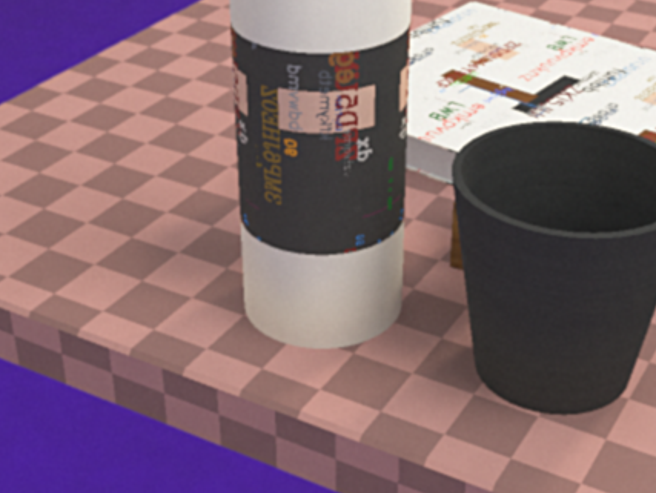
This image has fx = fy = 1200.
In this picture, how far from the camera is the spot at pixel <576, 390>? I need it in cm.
39 cm
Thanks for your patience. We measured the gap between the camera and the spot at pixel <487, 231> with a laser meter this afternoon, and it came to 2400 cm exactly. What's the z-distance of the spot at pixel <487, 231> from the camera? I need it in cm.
It looks closer to 37 cm, so I'd double-check that 2400 cm.
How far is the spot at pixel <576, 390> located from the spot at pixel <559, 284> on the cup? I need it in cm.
5 cm
